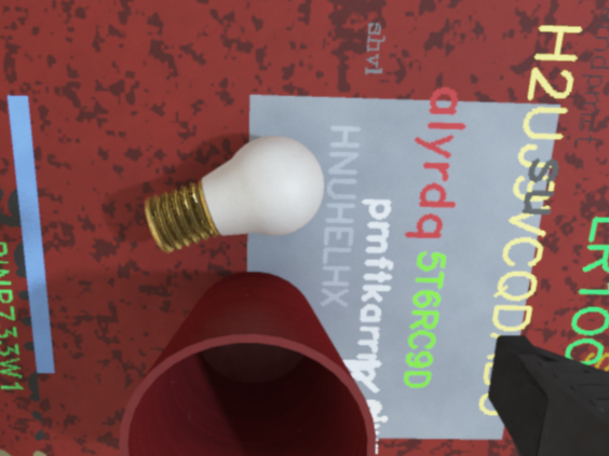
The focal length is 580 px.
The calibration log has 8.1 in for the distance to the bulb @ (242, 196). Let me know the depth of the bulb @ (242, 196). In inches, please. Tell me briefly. The depth of the bulb @ (242, 196) is 8.1 in.
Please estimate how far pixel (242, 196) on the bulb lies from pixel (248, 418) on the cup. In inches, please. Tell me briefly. From pixel (242, 196) on the bulb to pixel (248, 418) on the cup it is 3.9 in.
